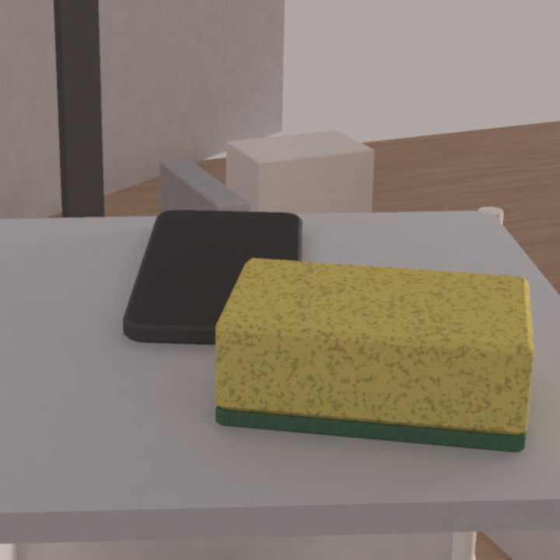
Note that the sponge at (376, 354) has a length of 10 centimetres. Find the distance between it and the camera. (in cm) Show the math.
Actual size = 10.0 cm (as stated)
Endpoints: (215, 336), (532, 365)
Apparent size = sqrt((532 - 215)**2 + (365 - 336)**2) = 318 px
Focal length ~ 1340 px
Depth = focal length * actual size / apparent size = 1340 * 10.0 / 318 = 42.1 cm
